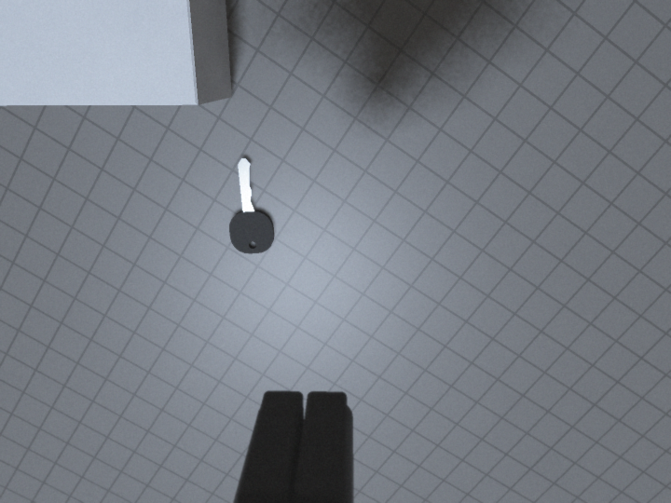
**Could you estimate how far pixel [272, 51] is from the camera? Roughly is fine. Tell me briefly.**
Close to 26 cm.

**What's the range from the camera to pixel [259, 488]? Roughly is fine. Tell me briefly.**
That's 9 cm.

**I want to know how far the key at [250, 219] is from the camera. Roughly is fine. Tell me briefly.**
Estimated at 28 cm.

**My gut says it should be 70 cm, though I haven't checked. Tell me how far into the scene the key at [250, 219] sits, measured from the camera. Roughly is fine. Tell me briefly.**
It's about 28 cm away.

